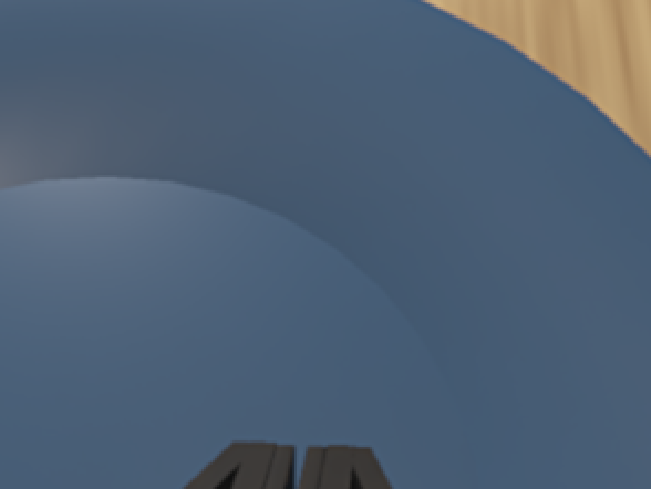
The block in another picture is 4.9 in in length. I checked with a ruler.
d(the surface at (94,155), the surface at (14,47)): 1 in.
